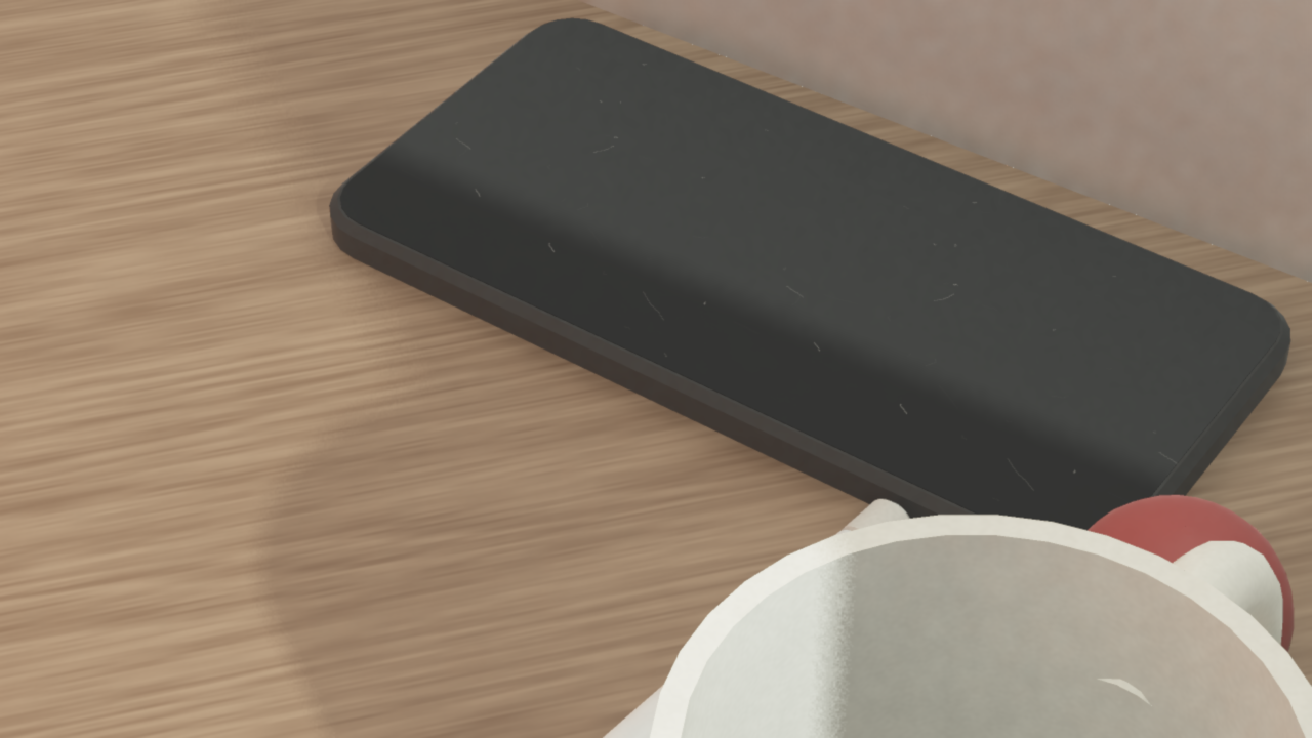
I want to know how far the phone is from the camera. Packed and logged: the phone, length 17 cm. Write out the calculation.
Actual span ≈ 17.0 cm (from the question)
Endpoints: (410, 129), (1212, 461)
Span in pixels = sqrt((1212 - 410)^2 + (461 - 129)^2) = 868 px
Focal length ≈ 2920 px
Depth = focal length * actual span / span in pixels = 2920 * 17.0 / 868 = 57.2 cm
